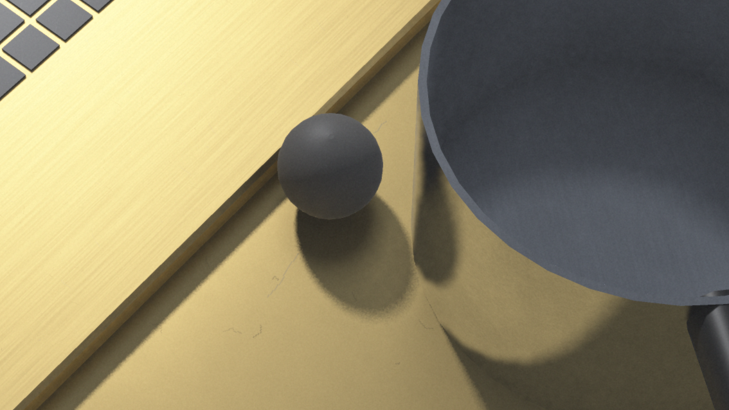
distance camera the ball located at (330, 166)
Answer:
76 cm
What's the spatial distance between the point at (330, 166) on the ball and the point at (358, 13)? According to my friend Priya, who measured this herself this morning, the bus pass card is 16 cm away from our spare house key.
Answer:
9 cm
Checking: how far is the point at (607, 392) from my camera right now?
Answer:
73 cm
